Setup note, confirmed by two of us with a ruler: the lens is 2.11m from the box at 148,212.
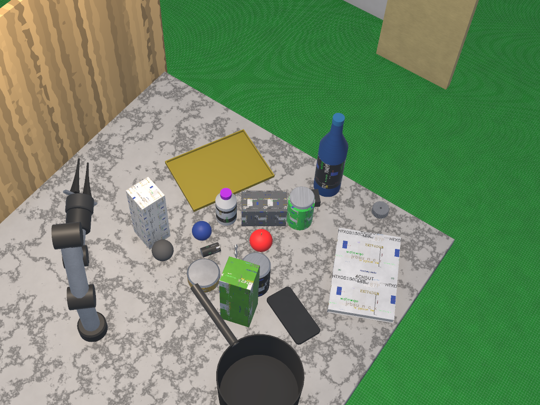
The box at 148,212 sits 2.11m from the camera.
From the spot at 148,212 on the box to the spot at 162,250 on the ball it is 0.14m.
